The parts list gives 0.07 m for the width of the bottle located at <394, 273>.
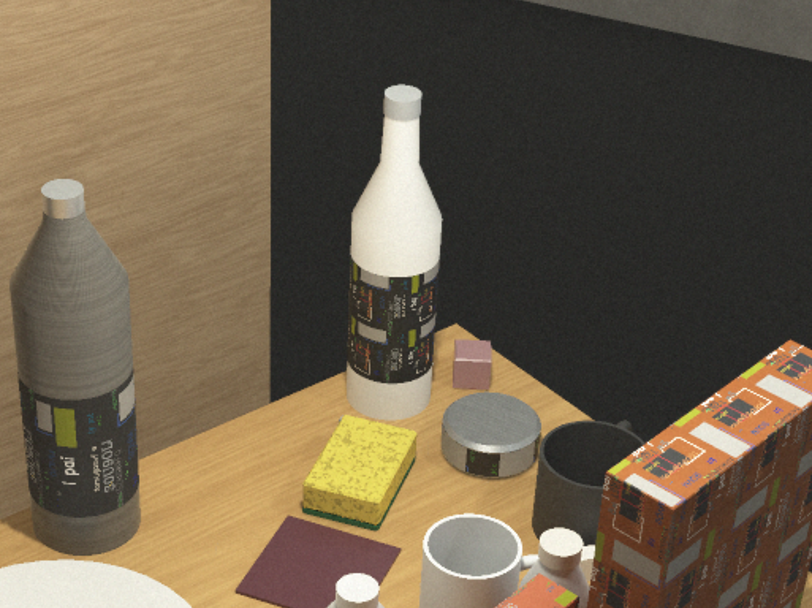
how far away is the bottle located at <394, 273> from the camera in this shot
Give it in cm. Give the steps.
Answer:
Real span = 7.0 cm (from the question)
Opposite edges: (352, 250), (439, 254)
Span in pixels = √((439 − 352)² + (254 − 250)²) = 87 px
Focal length ≈ 1860 px
Depth = focal length × real span / span in pixels = 1860 × 7.0 / 87 = 149.7 cm
